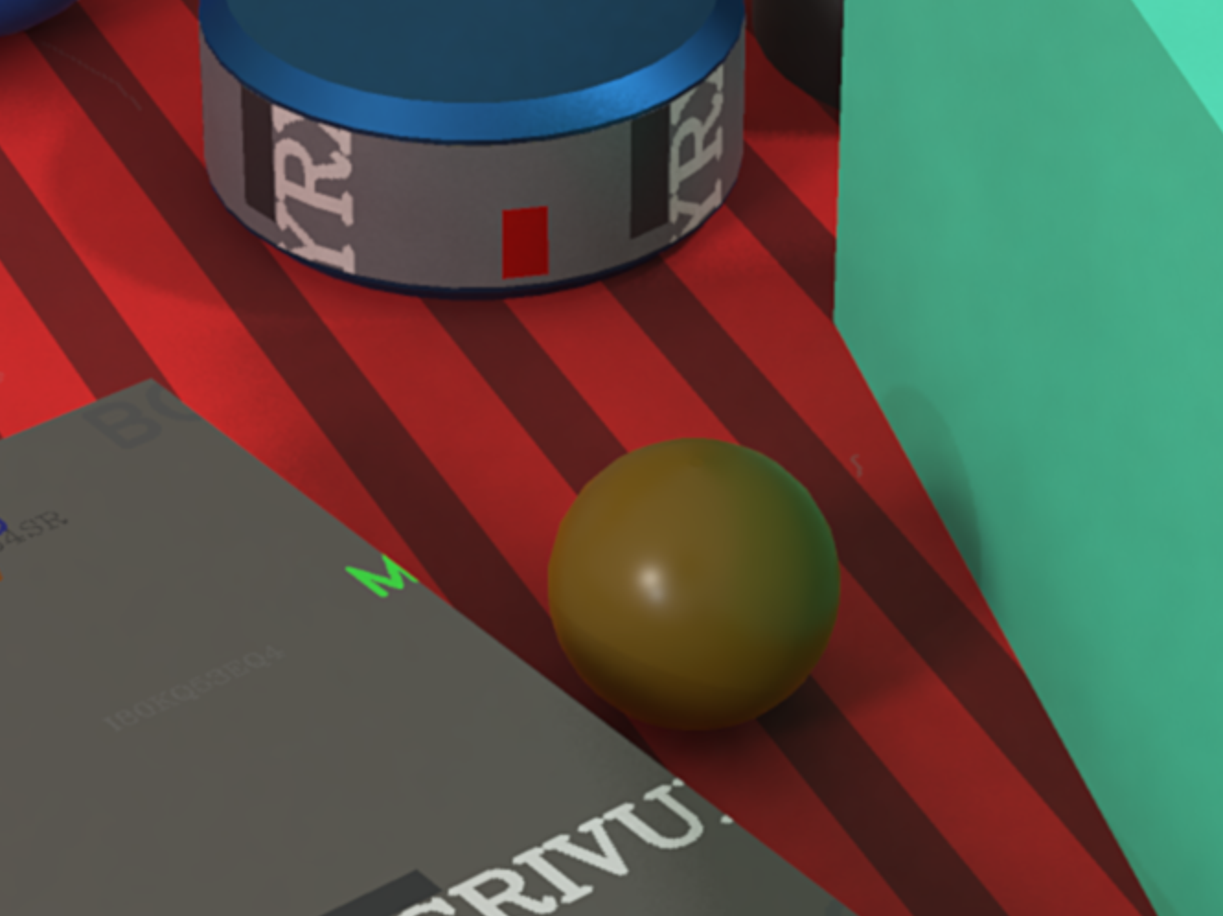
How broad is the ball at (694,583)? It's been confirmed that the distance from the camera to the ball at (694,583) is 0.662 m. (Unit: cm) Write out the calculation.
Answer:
Distance from the camera ≈ 66.2 cm, as given
Edge pixels: (548, 583), (839, 583)
Size in pixels = 839 - 548 = 291 px
Focal length ≈ 5400 px
True size = distance from the camera * size in pixels / focal length = 66.2 * 291 / 5400 = 3.6 cm
